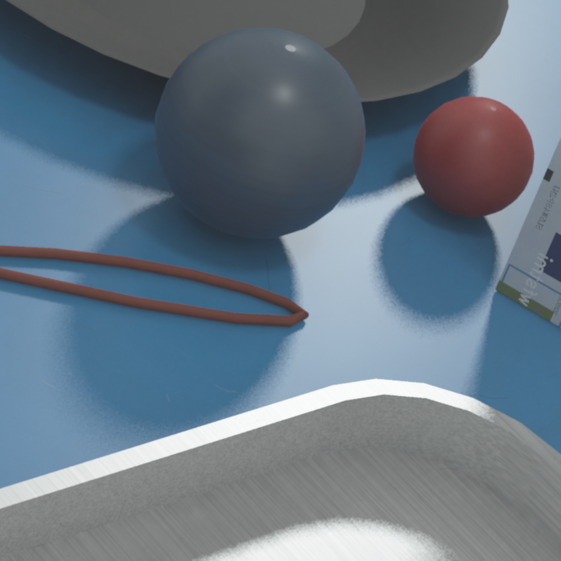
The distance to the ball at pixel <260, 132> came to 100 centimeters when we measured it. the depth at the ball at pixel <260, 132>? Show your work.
Distance from the camera = 100.0 cm (given)
Answer: 100.0 cm
